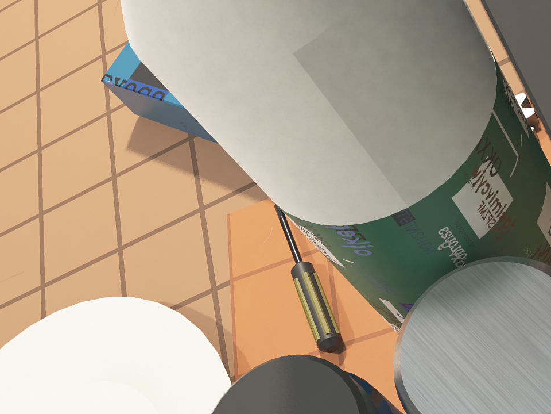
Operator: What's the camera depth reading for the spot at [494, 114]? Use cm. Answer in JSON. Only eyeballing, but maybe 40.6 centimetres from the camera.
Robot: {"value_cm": 31.3}
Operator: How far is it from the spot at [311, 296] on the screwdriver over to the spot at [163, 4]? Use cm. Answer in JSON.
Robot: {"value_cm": 25.6}
